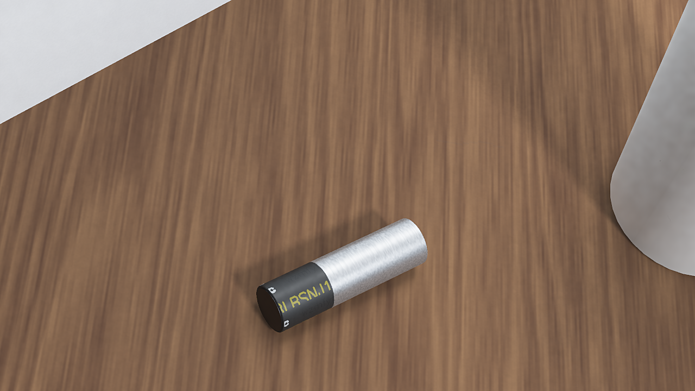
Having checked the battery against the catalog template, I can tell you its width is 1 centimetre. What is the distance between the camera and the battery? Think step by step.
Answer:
True size ≈ 1.0 cm (your figure)
Endpoints: (331, 252), (352, 296)
Apparent size = √((352 - 331)² + (296 - 252)²) = 49 px
Focal length ≈ 1550 px
Depth = focal length · true size / apparent size = 1550 · 1.0 / 49 = 31.6 cm
